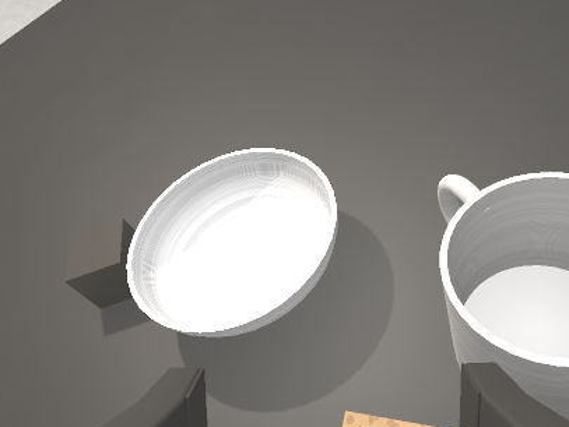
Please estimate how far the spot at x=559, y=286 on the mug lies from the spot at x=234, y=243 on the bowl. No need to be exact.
0.21 m

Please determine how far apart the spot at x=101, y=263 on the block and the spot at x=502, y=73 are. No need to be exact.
0.32 m

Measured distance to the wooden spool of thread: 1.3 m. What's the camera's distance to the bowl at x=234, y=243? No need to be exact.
0.35 m

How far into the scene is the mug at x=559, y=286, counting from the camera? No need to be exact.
0.26 m

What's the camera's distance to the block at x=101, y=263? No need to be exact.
0.33 m

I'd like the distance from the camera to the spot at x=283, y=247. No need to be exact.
0.33 m

